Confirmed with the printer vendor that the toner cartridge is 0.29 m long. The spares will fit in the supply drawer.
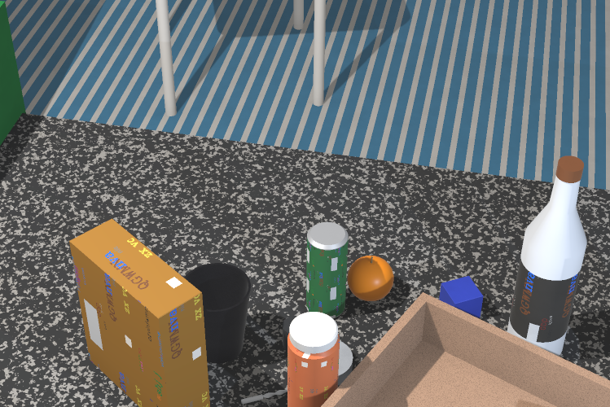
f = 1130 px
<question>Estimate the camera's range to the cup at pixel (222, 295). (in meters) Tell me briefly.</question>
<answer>Roughly 1.47 m.</answer>
